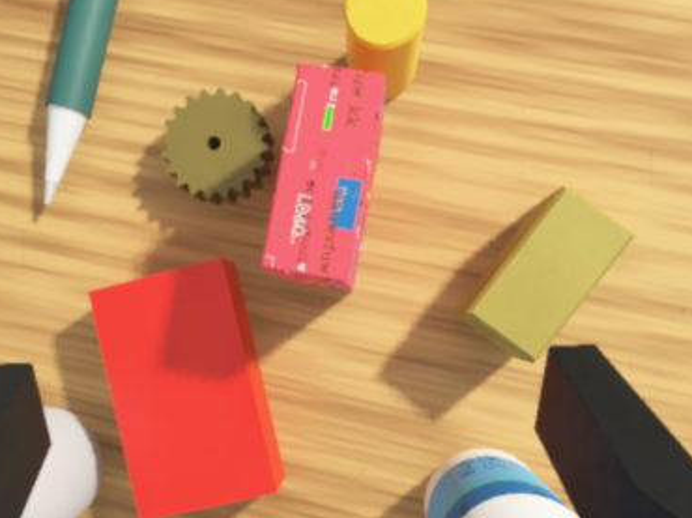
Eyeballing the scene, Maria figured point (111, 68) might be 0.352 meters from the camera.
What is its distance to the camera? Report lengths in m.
0.298 meters.
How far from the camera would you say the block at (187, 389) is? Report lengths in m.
0.259 meters.
